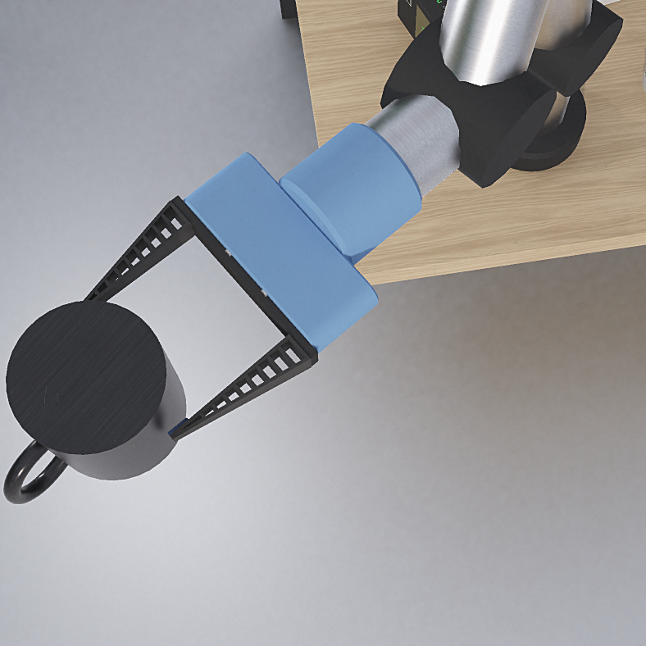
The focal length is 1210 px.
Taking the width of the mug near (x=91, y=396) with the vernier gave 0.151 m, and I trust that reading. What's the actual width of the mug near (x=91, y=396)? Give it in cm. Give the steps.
True size ≈ 15.1 cm (as stated)
So the width is 15.1 cm.
